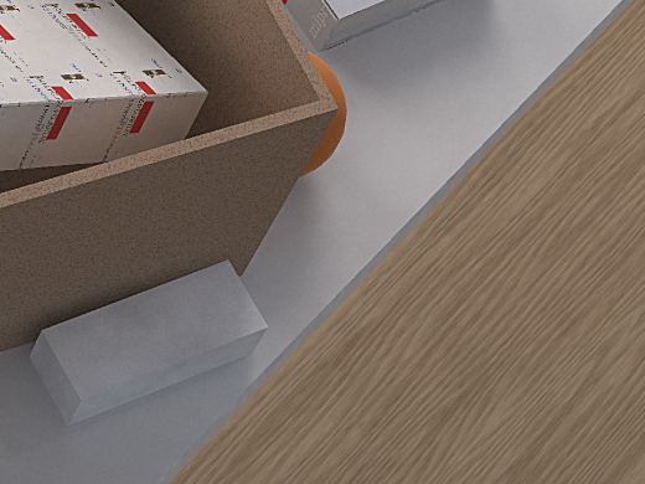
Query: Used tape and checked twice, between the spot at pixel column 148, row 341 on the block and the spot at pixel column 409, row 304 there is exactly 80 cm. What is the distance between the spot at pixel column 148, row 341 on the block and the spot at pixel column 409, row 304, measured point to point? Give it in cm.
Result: 80 cm
